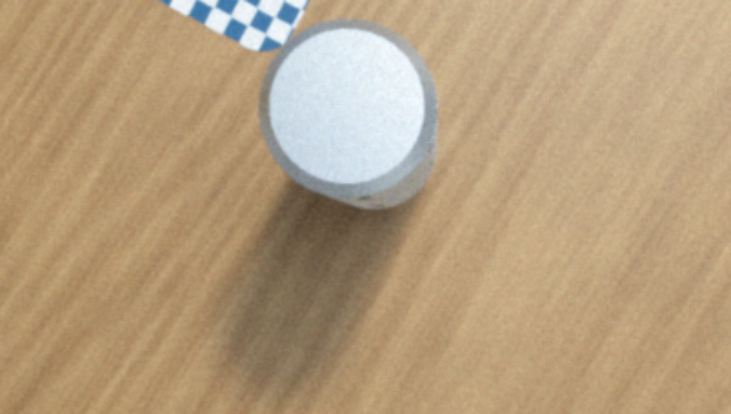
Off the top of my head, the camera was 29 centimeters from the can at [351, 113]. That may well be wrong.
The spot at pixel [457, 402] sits 42 centimeters from the camera.
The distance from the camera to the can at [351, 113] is 29.2 centimeters.
